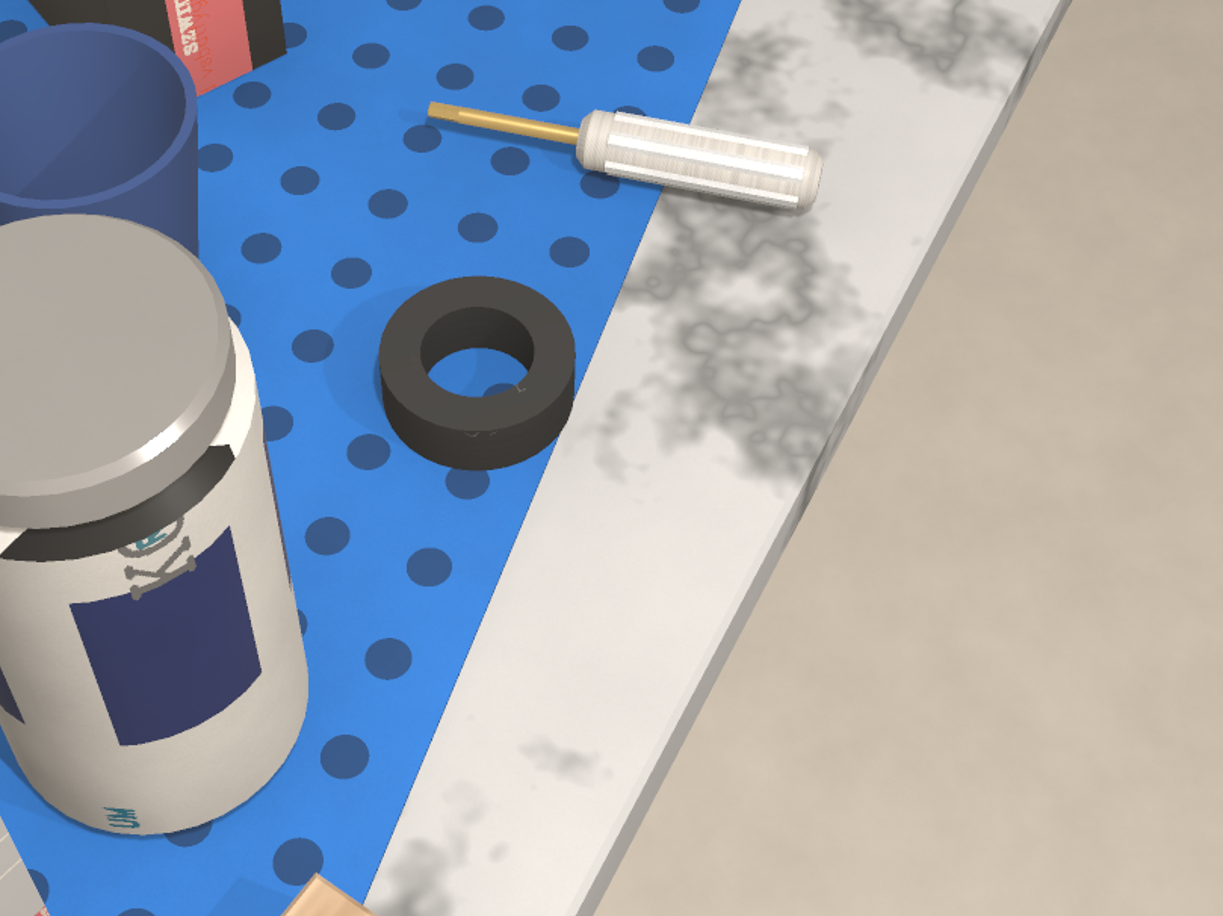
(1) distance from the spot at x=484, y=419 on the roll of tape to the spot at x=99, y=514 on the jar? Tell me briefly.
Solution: Just about 17.7 cm.
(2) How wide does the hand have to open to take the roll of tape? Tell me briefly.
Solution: Around 5.3 cm across.
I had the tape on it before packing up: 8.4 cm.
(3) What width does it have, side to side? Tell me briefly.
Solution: 8.4 cm wide.
